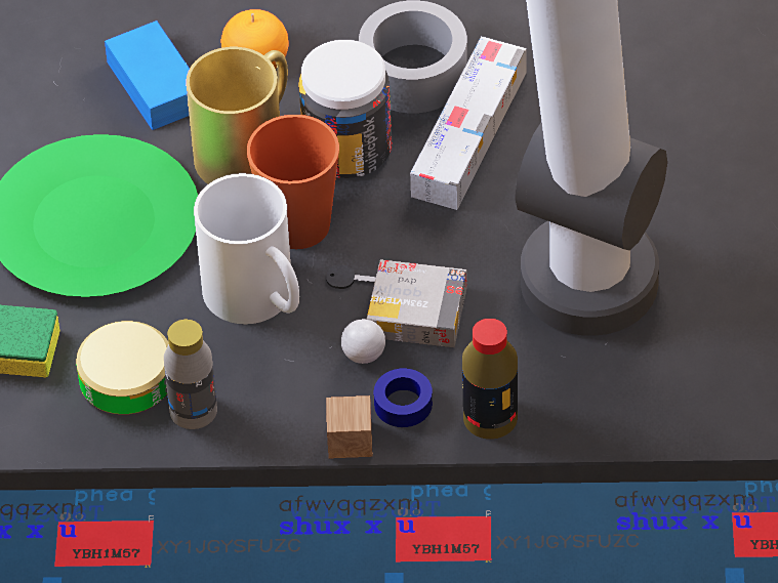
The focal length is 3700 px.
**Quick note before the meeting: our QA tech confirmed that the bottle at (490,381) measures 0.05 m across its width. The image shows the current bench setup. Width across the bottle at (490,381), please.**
0.05 m

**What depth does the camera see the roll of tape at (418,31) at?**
3.78 m

